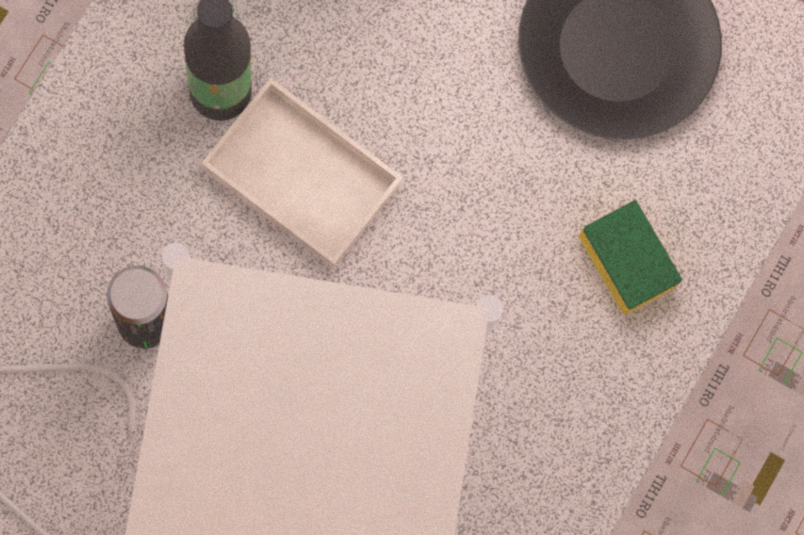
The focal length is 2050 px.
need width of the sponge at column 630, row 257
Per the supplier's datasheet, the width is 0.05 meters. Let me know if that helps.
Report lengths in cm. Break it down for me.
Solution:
Physical size ≈ 5.0 cm (your figure)
So the width is 5.0 cm.
